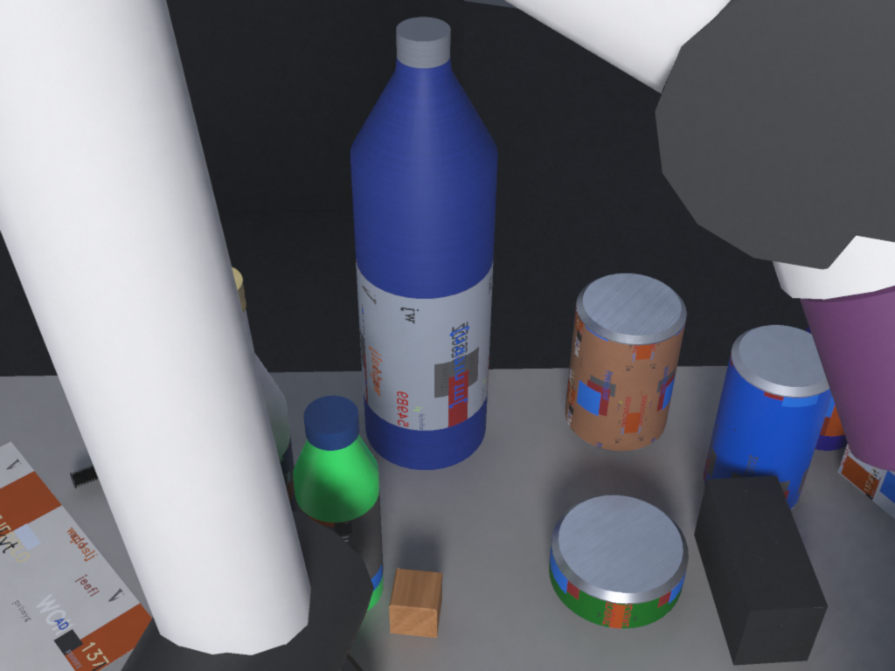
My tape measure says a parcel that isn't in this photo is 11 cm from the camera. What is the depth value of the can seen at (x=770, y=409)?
69.9 cm
